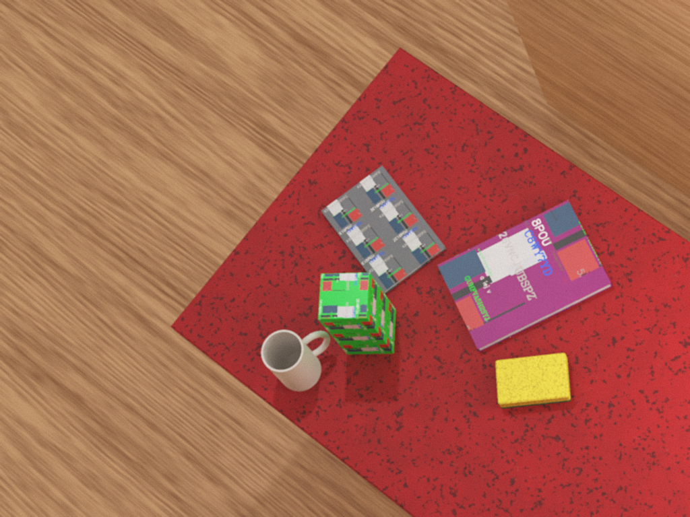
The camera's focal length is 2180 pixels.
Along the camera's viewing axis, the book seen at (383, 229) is 3.43 m out.
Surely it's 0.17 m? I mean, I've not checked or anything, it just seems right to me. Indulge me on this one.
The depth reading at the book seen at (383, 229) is 3.43 m.
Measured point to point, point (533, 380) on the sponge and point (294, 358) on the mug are 0.39 m apart.
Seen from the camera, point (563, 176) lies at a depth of 3.39 m.
